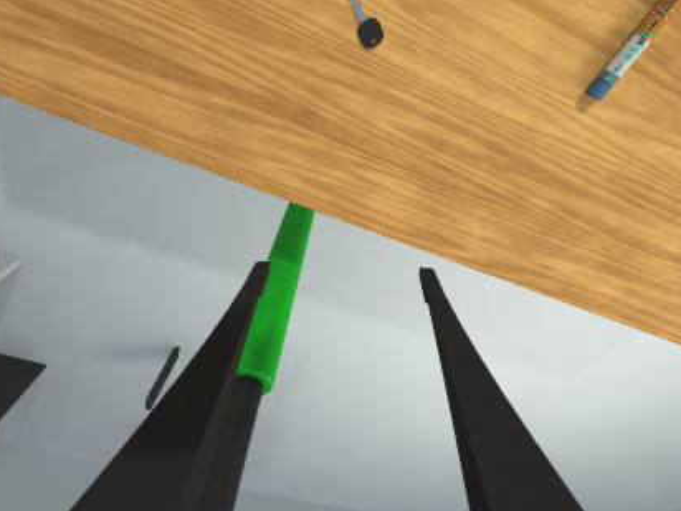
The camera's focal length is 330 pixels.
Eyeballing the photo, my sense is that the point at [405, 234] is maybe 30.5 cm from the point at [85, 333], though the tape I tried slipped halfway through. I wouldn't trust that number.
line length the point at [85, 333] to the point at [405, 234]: 250 cm
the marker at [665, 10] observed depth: 24.7 cm
